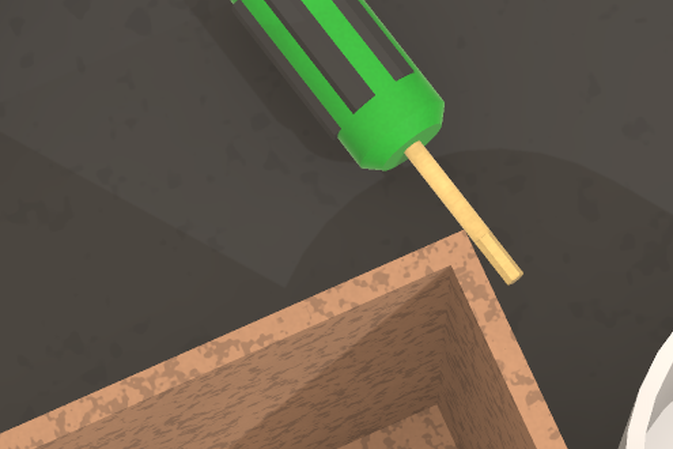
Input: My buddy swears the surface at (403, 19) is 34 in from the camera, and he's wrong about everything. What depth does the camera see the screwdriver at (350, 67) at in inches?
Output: 29
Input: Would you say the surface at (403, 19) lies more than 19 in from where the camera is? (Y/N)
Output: Y.
